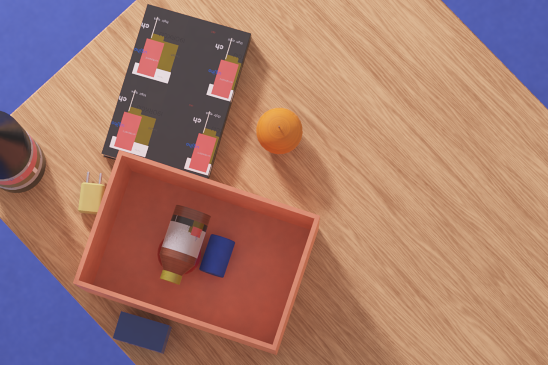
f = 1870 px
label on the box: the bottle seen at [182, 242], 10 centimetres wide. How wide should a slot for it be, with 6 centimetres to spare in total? It works out to 16 centimetres.
